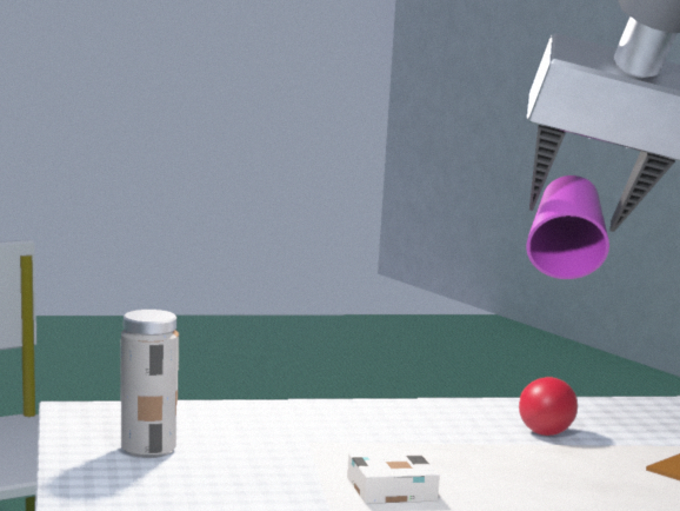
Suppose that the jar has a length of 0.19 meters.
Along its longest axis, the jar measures 0.19 meters.
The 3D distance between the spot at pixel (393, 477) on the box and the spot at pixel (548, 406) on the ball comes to 0.34 meters.
